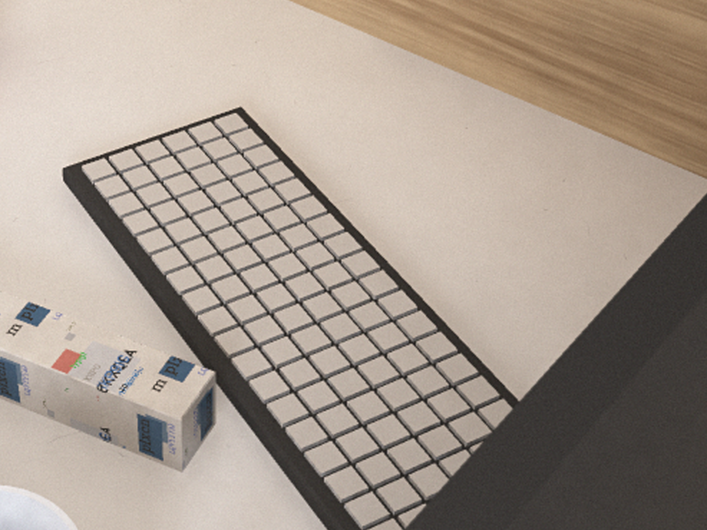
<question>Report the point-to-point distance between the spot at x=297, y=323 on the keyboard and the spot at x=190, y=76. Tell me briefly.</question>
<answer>About 264 millimetres apart.</answer>
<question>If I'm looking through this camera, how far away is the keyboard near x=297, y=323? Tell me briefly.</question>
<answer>Depth: 855 millimetres.</answer>
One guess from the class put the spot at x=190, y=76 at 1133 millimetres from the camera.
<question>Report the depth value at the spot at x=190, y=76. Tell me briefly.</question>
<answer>Approximately 1048 millimetres.</answer>
